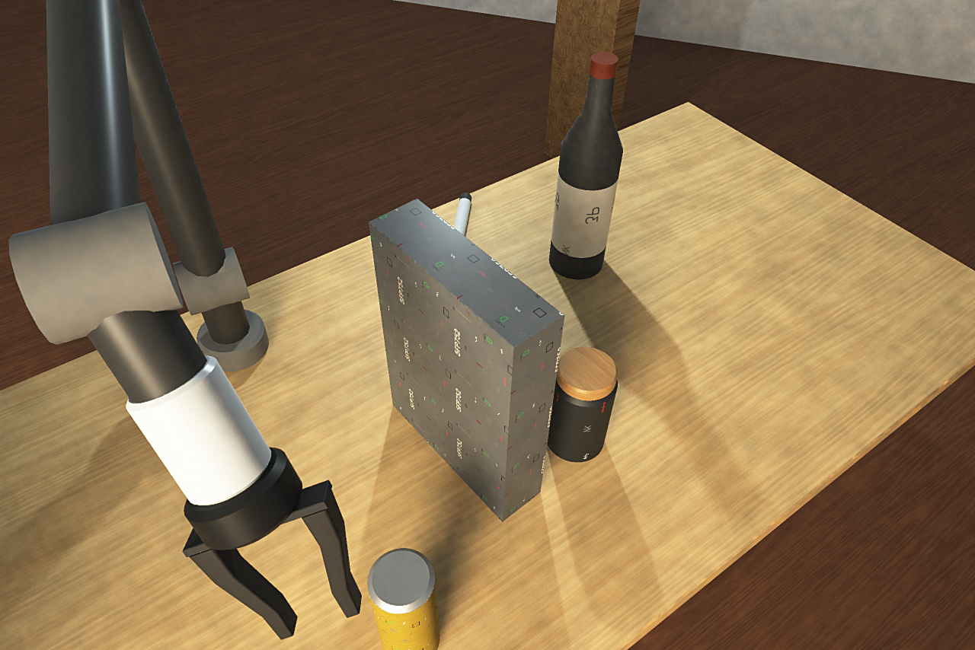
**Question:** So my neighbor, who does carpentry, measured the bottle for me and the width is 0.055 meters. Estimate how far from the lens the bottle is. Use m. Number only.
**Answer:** 0.663

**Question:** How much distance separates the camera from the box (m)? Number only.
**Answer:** 0.467

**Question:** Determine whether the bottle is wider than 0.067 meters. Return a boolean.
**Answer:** false

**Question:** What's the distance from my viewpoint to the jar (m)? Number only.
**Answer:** 0.543

